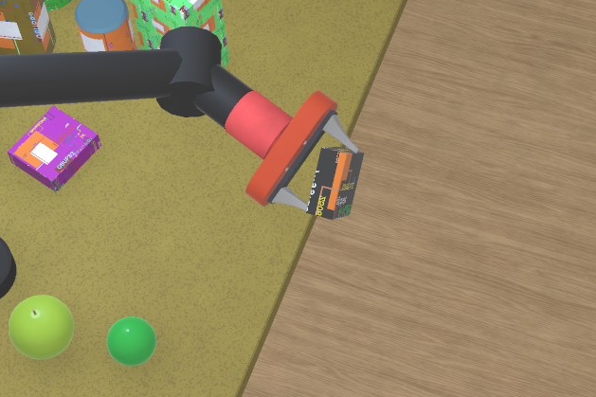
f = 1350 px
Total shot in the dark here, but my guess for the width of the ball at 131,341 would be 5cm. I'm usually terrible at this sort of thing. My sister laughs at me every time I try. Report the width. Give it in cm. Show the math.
Depth ≈ 152.7 cm
Edges: (114, 358), (148, 324)
Span in the image = sqrt((148 - 114)^2 + (358 - 324)^2) = 48 px
Actual span = depth * span in the image / focal length = 152.7 * 48 / 1350 = 5.4 cm
